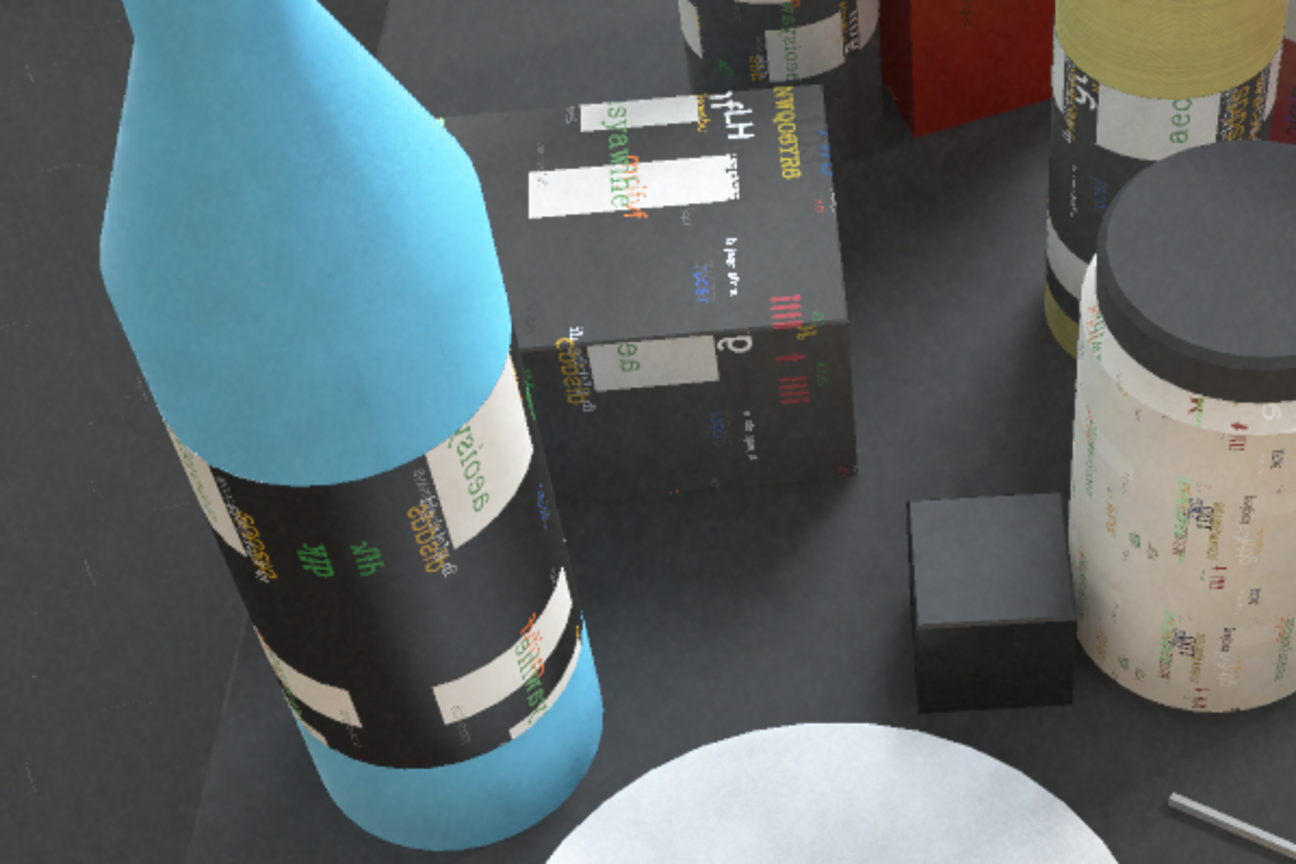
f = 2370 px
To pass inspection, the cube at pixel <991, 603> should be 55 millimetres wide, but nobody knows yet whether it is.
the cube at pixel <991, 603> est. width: 41 millimetres
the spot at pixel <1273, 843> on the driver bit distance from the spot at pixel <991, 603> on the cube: 93 millimetres
